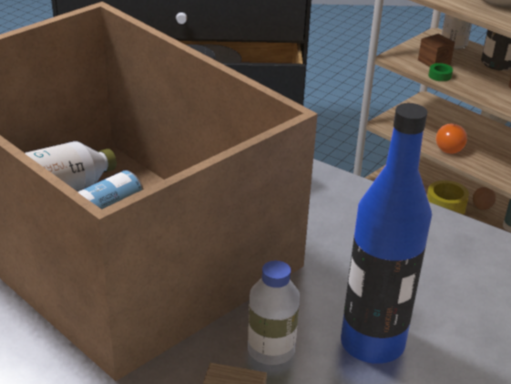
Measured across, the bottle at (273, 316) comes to 5.3 centimeters.
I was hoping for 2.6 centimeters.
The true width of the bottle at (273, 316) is 5.3 centimeters.
